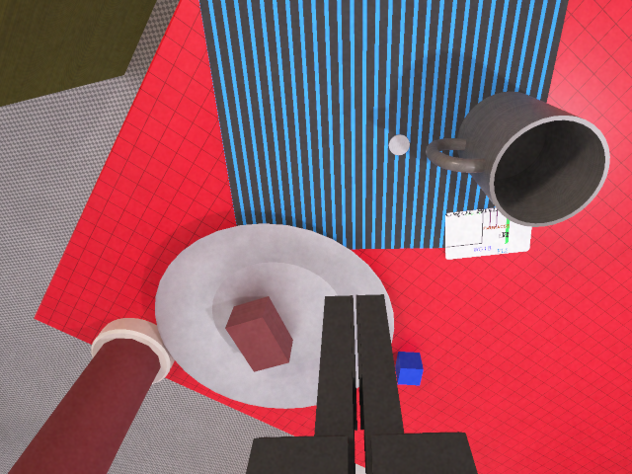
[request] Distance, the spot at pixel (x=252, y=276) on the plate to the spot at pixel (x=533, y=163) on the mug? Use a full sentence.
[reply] The distance from the spot at pixel (x=252, y=276) on the plate to the spot at pixel (x=533, y=163) on the mug is 30 cm.
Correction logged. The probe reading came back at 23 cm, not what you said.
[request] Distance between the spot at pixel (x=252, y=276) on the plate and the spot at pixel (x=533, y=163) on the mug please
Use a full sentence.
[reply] Taking depth into account, the spot at pixel (x=252, y=276) on the plate and the spot at pixel (x=533, y=163) on the mug are 23 cm apart.
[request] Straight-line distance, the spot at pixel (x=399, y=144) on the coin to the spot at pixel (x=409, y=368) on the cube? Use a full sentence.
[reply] The spot at pixel (x=399, y=144) on the coin and the spot at pixel (x=409, y=368) on the cube are 19.9 cm apart.
